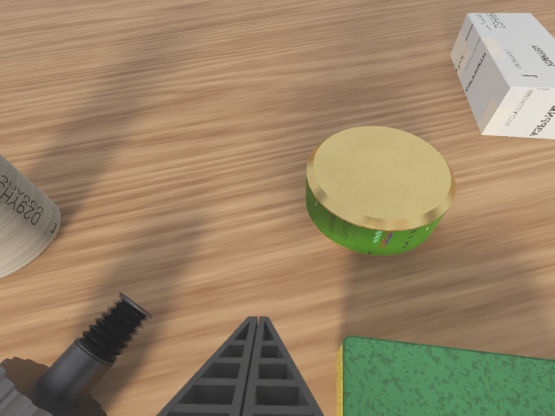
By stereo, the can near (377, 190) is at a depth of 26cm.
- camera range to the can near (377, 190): 26cm.
